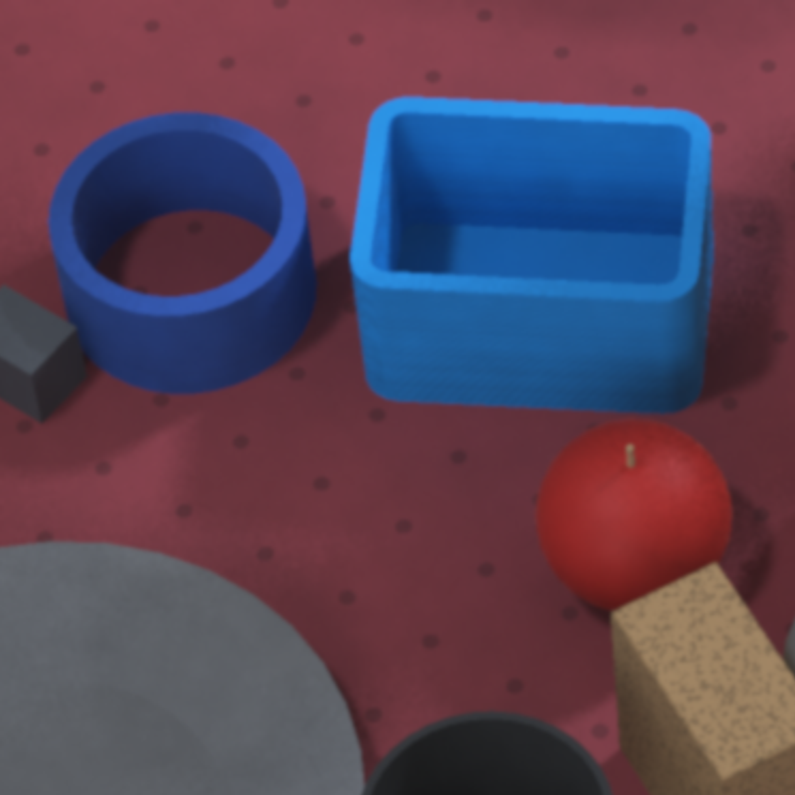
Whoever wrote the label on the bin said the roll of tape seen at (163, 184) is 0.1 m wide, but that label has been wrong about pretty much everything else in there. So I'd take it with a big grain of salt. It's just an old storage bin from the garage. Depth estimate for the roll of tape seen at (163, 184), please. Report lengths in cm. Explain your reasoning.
Real size ≈ 9.1 cm
Endpoints: (58, 278), (309, 228)
Apparent size = √((309 - 58)² + (278 - 228)²) = 256 px
Focal length ≈ 4800 px
Depth = focal length × real size / apparent size = 4800 × 9.1 / 256 = 170.6 cm
